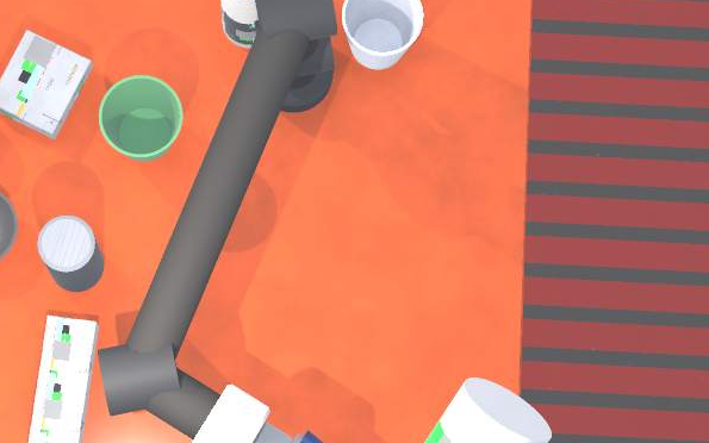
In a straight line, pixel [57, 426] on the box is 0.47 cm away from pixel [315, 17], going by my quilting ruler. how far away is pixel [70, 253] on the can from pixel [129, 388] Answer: Looks like 0.17 m.
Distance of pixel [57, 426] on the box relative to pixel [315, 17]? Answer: I think there's been a mix-up: it looks like 0.47 m, not 0.47 cm.
